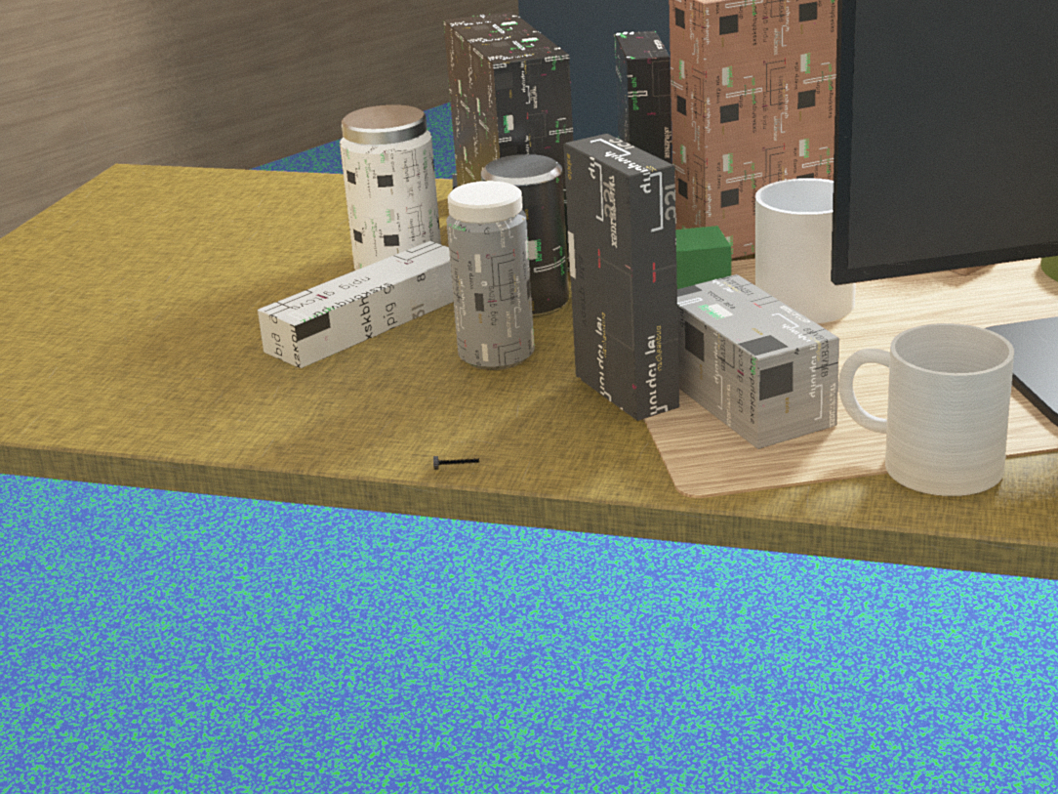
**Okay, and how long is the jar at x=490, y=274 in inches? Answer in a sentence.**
The true length of the jar at x=490, y=274, not its pixel size, is 5.7 inches.

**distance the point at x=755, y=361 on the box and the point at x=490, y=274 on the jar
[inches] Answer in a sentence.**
The direct distance between the point at x=755, y=361 on the box and the point at x=490, y=274 on the jar works out to 9.1 inches.

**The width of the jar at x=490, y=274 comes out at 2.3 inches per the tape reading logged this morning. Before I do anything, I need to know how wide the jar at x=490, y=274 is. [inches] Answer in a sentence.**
For the jar at x=490, y=274, the width is 2.3 inches.

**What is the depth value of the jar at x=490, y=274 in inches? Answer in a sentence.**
Seen from the camera, the jar at x=490, y=274 lies at a depth of 47.6 inches.

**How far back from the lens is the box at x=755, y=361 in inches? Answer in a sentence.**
Relative to the camera, the box at x=755, y=361 sits at a depth of 42.7 inches.

